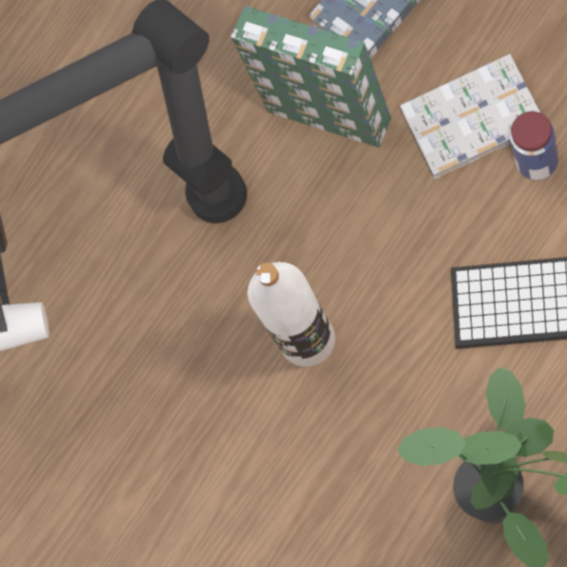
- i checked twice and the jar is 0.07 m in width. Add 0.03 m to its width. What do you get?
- 0.1 m.
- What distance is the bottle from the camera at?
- 3.16 m.
